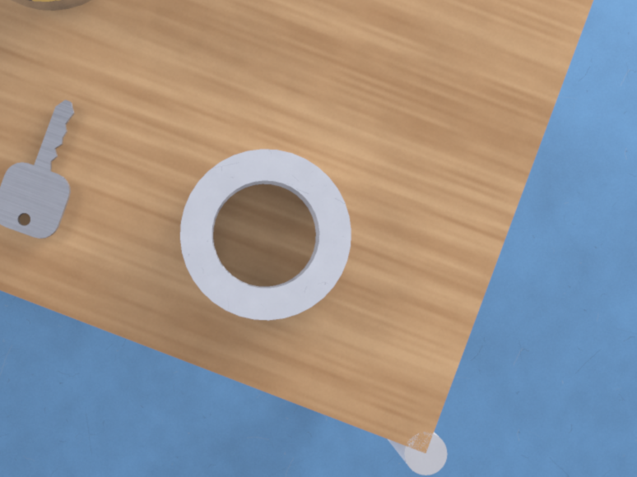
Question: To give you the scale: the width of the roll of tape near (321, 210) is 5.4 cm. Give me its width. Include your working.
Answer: Actual size: about 5.4 cm (from the question)
Answer: 5.4 cm
